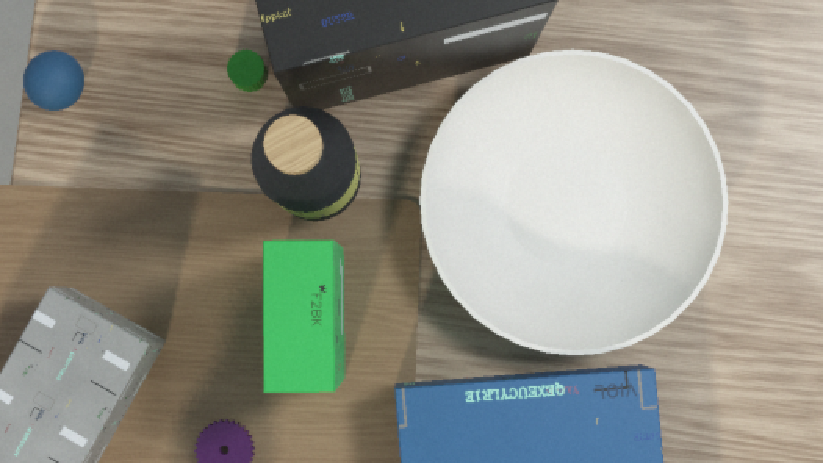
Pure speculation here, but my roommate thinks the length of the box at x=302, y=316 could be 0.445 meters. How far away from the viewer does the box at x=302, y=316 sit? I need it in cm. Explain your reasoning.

Actual span ≈ 8.3 cm
Opposite edges: (304, 241), (304, 391)
Span in pixels = 391 − 241 = 150 px
Focal length ≈ 1680 px
Depth = focal length × actual span ÷ span in pixels = 1680 × 8.3 ÷ 150 = 93.0 cm
